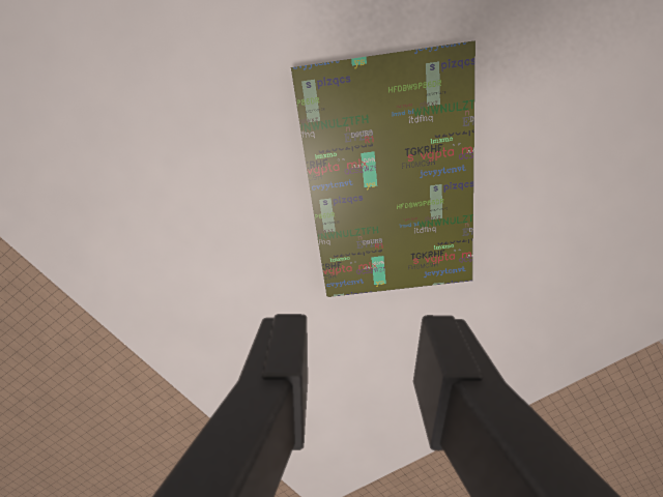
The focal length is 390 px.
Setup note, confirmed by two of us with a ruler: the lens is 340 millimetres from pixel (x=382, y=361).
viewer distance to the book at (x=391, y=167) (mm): 265
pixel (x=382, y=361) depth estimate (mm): 340
